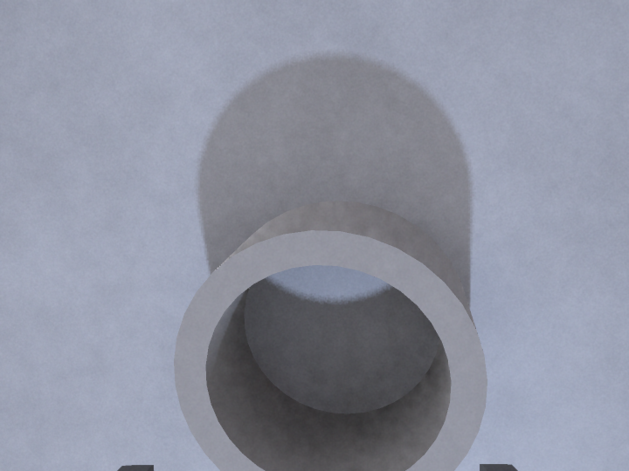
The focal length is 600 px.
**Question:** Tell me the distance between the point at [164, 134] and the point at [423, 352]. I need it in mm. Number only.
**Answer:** 127

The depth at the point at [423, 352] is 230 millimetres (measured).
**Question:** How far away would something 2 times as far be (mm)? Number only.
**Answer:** 460

